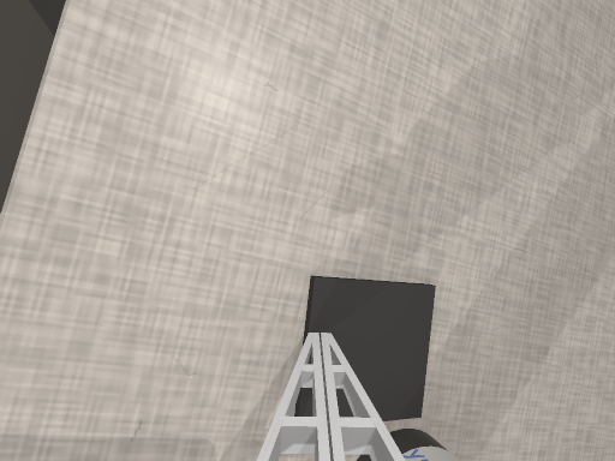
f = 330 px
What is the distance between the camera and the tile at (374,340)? I'd say 159 mm.
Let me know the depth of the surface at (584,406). Maybe 226 mm.
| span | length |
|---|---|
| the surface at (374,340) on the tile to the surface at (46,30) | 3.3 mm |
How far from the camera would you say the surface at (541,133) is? 204 mm.
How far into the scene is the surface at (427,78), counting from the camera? It's roughly 173 mm from the lens.
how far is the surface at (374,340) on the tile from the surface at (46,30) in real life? Roughly 946 mm. The 3.3 mm figure must have the wrong number or unit.
